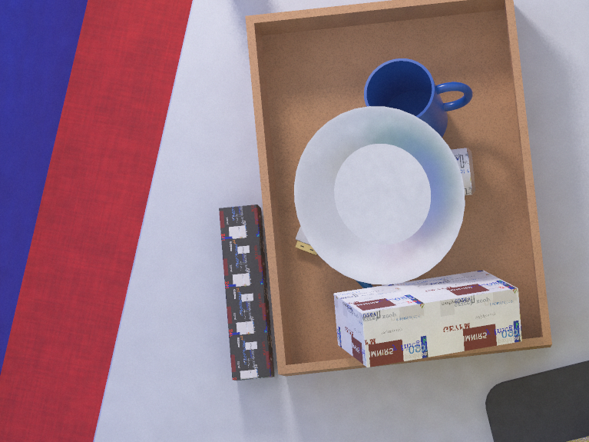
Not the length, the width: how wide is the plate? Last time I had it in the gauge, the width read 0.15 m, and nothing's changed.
0.15 m
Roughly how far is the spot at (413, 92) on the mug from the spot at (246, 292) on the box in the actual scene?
0.23 m
